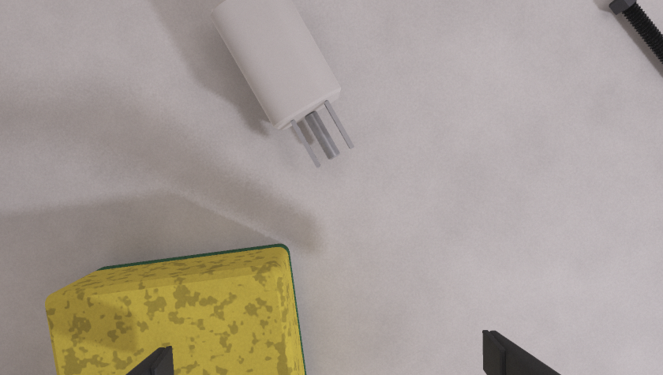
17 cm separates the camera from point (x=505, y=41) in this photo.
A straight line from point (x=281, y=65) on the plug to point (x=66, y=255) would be 9.8 cm long.
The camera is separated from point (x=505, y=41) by 17 cm.
